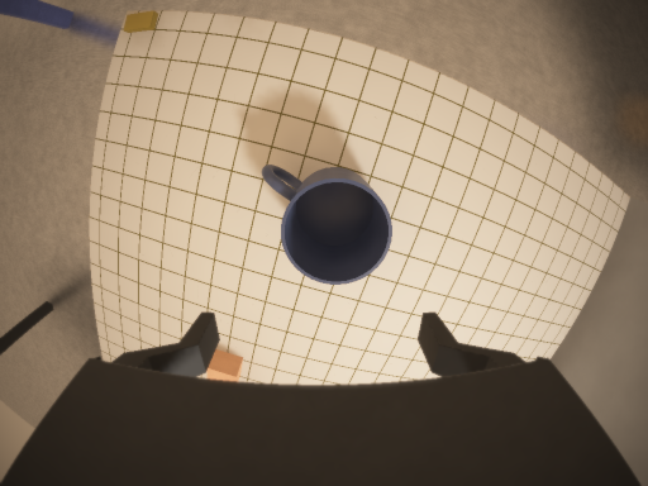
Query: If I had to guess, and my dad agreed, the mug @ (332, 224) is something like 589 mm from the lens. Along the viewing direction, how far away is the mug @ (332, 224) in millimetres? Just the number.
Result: 321
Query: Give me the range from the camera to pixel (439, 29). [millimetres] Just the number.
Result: 974
